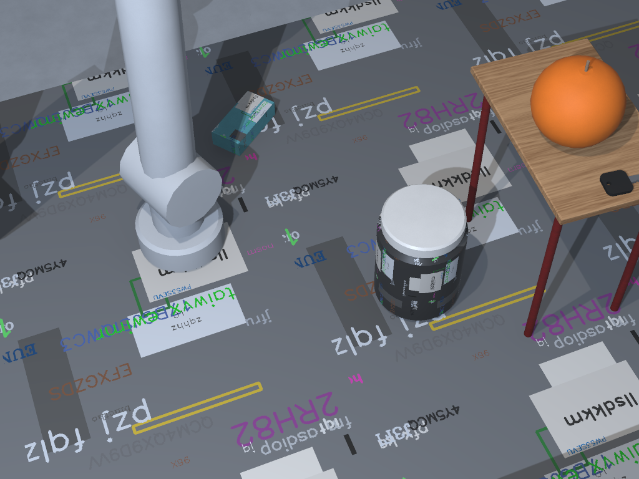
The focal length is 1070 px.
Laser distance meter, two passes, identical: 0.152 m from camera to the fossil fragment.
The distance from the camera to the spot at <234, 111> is 1.179 m.
